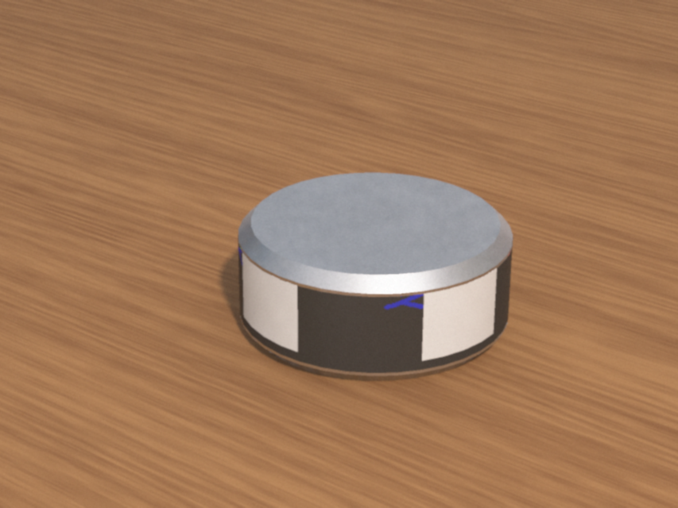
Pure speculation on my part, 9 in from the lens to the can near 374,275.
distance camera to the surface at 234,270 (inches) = 21
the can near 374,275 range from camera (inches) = 18
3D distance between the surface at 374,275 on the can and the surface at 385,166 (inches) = 7
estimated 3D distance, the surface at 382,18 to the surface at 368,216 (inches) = 13
